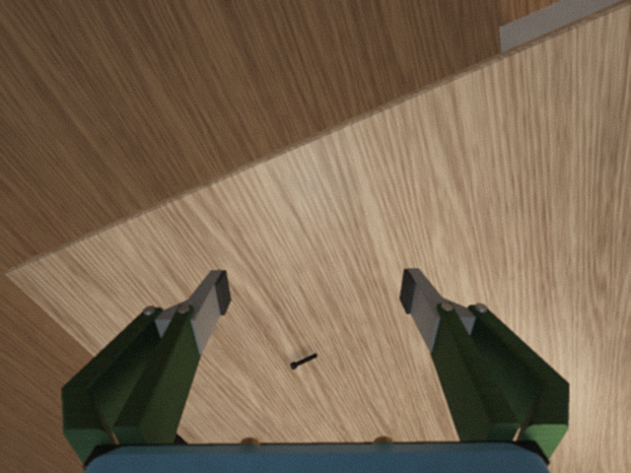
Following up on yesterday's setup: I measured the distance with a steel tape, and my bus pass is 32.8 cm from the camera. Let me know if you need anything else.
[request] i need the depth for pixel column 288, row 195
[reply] 20.8 cm
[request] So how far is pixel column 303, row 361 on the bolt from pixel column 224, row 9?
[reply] 80.5 cm
